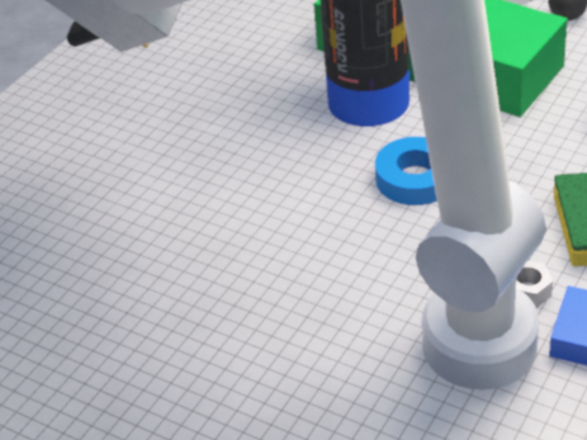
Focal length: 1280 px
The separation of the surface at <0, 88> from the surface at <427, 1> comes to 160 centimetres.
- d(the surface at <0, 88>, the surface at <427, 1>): 160 centimetres.
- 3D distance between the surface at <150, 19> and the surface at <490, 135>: 21 centimetres.
